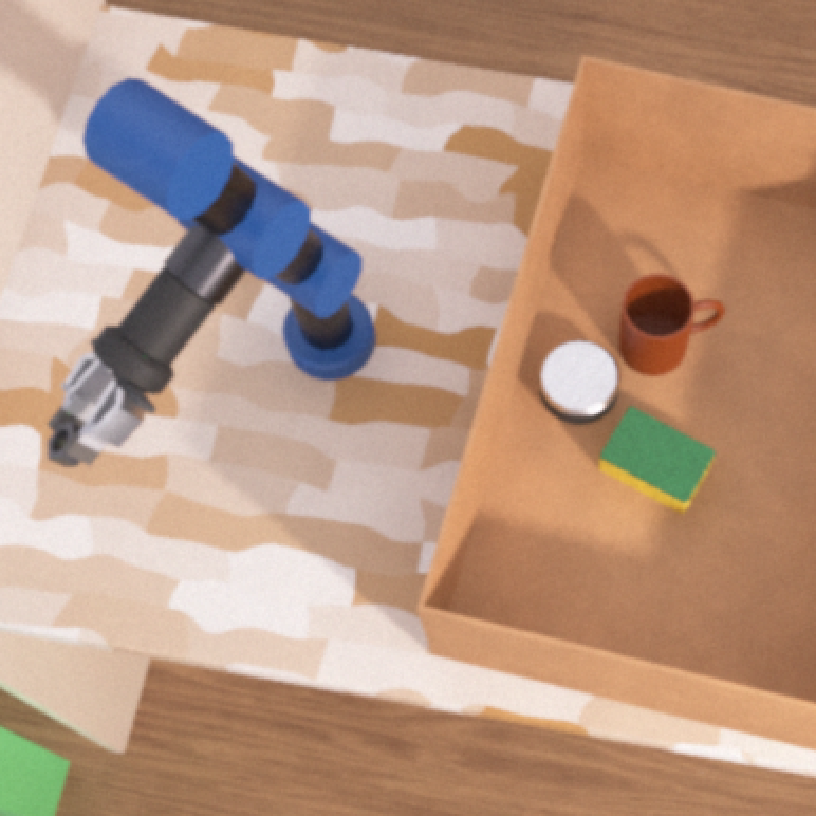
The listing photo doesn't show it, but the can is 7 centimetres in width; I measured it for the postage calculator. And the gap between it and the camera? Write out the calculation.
Actual size ≈ 7.0 cm (given)
Opposite edges: (540, 382), (618, 382)
Apparent size = 618 - 540 = 78 px
Focal length ≈ 1400 px
Distance from the camera = focal length × actual size / apparent size = 1400 × 7.0 / 78 = 125.6 cm
